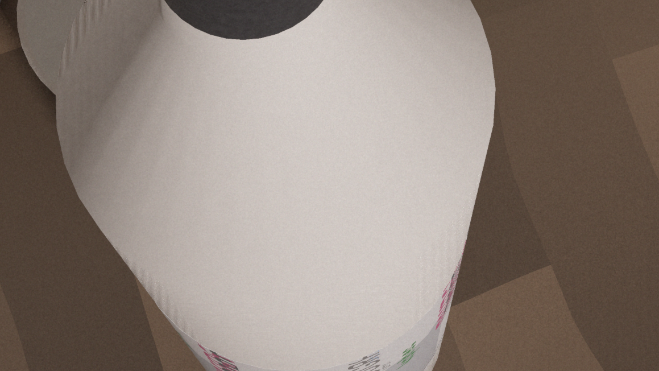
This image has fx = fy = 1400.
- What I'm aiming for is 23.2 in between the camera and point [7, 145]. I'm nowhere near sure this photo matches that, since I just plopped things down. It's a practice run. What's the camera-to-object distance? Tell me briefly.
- Estimated at 20.7 in.
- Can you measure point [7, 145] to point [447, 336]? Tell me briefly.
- My estimate is 7 in.
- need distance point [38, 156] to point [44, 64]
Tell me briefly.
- Approximately 1.4 in.
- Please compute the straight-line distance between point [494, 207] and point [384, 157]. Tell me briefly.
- My estimate is 10.5 in.
